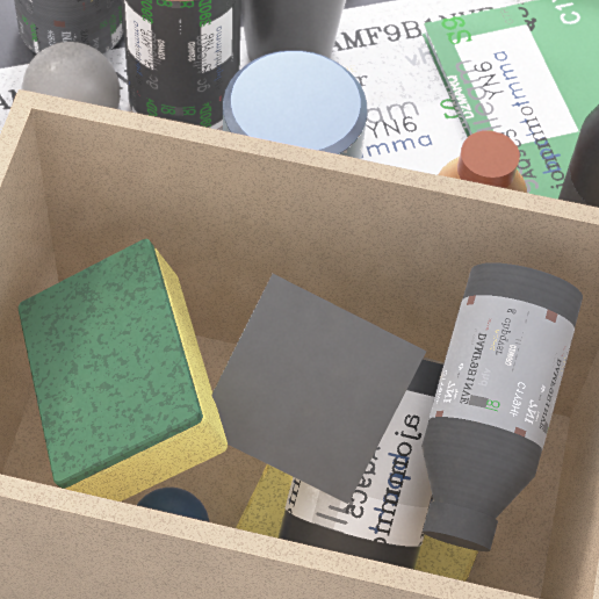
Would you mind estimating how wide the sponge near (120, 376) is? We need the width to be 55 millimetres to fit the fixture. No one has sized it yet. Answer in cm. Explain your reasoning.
Depth ≈ 69.1 cm
Edge pixels: (36, 398), (199, 350)
Apparent span = √((199 − 36)² + (398 − 350)²) = 170 px
Focal length ≈ 1570 px
Actual span = depth × apparent span ÷ focal length = 69.1 × 170 ÷ 1570 = 7.5 cm
